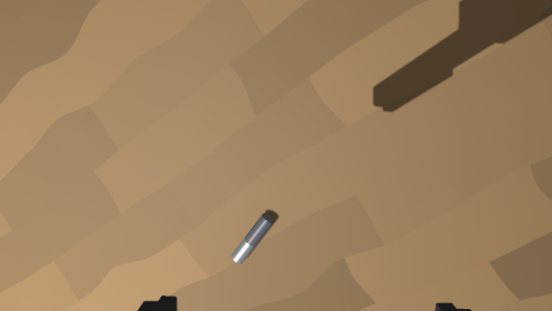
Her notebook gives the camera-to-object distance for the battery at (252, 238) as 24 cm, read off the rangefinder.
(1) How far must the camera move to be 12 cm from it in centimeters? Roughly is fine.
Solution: 12 cm
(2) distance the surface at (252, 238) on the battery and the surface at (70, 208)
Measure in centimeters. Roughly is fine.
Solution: 13 cm
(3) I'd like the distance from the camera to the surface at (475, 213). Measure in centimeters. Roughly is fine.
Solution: 22 cm
